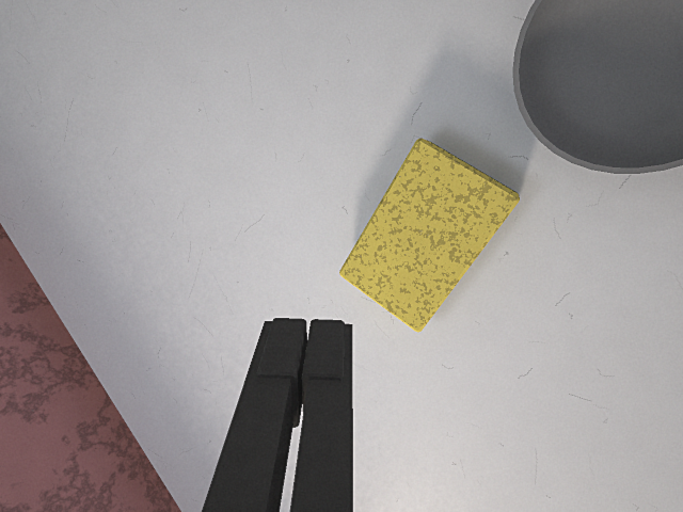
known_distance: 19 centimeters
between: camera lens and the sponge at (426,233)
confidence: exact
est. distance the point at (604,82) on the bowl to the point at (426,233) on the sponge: 9.9 centimeters
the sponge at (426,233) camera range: 19 centimeters
